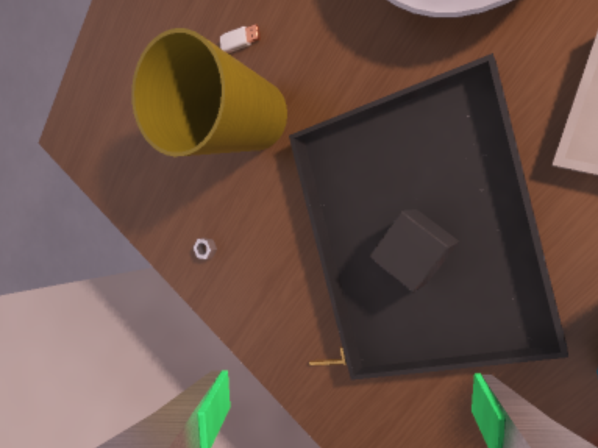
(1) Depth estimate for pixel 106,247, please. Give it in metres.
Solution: It's about 1.883m away.
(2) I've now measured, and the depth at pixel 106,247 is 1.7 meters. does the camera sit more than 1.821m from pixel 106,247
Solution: nope
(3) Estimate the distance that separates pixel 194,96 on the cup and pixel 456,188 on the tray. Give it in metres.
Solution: 0.211m
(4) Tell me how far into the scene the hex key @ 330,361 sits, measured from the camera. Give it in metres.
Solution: 0.363m.
